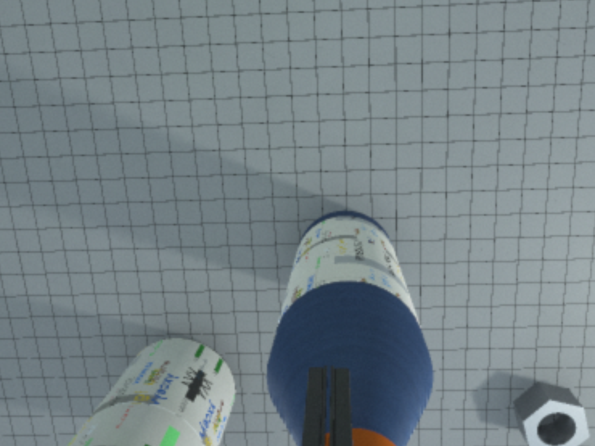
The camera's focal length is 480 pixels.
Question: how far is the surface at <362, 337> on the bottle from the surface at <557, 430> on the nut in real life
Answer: 244 mm

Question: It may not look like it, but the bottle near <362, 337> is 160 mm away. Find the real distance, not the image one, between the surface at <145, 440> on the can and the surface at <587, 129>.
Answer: 298 mm

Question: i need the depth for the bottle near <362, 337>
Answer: 160 mm

